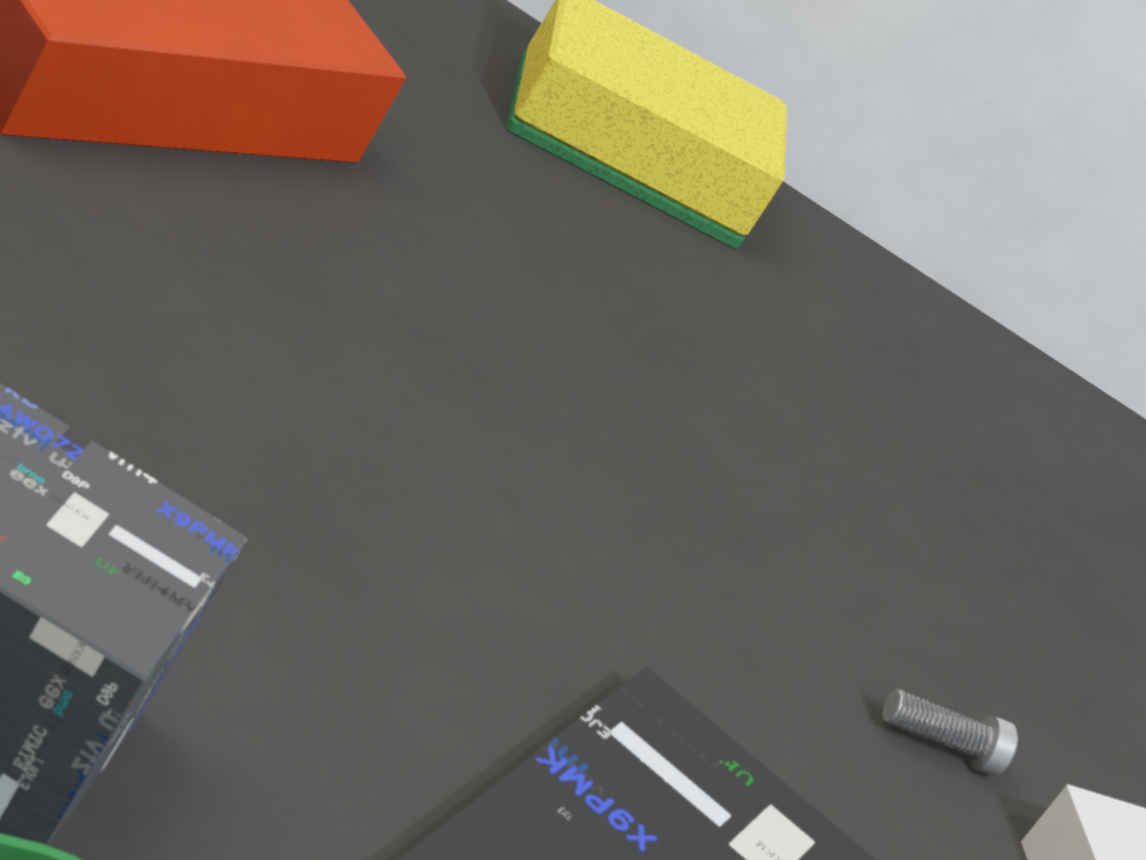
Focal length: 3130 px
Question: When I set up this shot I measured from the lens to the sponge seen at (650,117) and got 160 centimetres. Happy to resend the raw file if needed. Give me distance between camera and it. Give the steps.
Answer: Distance = 160.0 cm (given)
No estimate is needed, so the answer is 160.0 cm.
